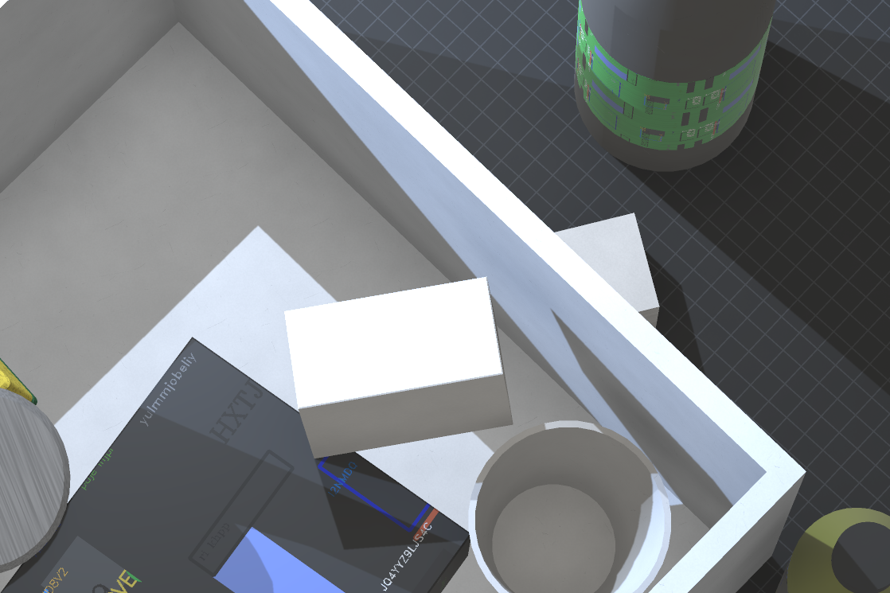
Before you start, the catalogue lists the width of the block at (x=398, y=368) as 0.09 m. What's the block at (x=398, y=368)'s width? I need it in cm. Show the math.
Actual size ≈ 9.0 cm (as stated)
Answer: 9.0 cm
